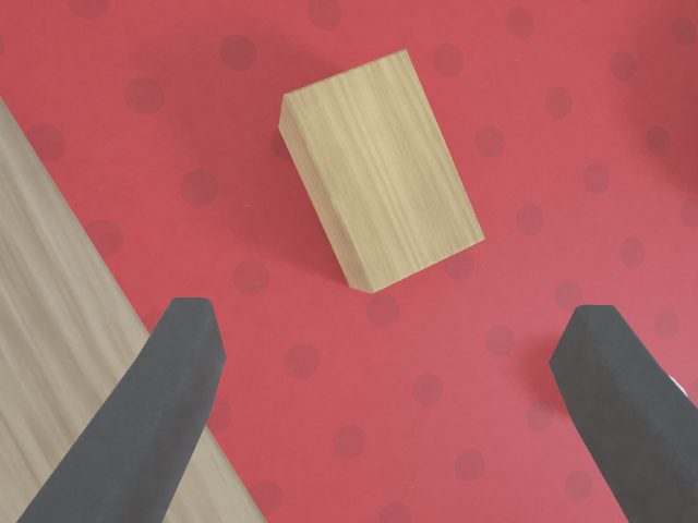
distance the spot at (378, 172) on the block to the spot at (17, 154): 153 mm
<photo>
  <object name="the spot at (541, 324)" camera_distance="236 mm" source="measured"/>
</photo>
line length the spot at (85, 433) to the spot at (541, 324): 218 mm
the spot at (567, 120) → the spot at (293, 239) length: 160 mm
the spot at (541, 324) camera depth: 236 mm
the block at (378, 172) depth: 173 mm
